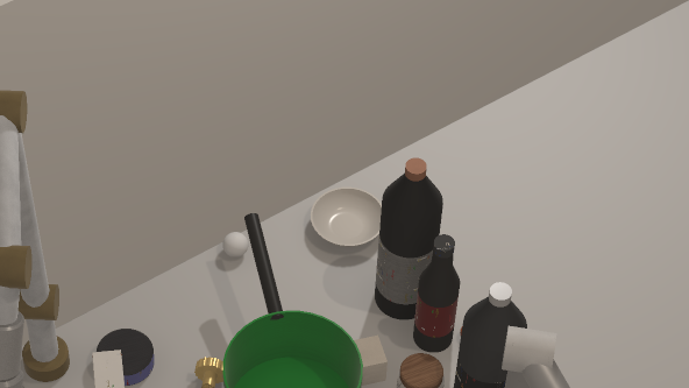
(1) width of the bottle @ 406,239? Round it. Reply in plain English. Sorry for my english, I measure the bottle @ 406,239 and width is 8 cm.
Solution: The bottle @ 406,239 has a width of 8 cm.
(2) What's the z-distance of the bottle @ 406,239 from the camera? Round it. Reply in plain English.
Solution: The bottle @ 406,239 sits 284 cm from the camera.
